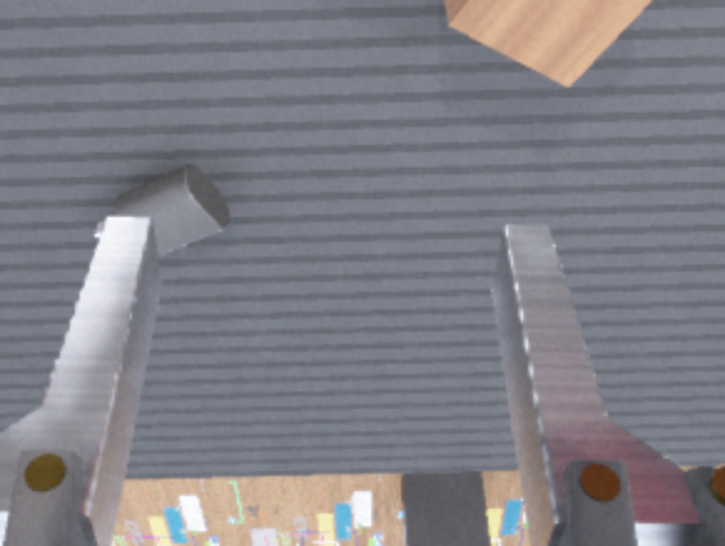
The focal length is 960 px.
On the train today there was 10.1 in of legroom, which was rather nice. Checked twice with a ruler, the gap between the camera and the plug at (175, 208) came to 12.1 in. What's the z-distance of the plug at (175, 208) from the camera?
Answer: 12.1 in
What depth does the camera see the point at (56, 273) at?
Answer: 13.9 in
